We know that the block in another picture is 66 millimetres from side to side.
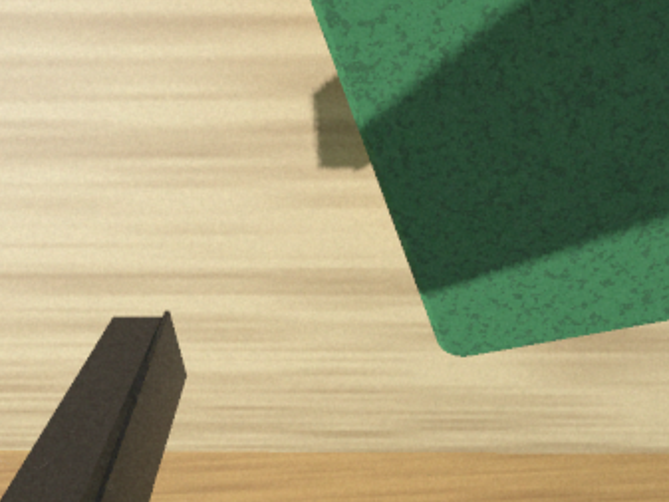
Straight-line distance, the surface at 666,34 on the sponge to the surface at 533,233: 26 millimetres.
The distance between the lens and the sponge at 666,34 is 66 millimetres.
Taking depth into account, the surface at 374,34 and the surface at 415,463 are 125 millimetres apart.
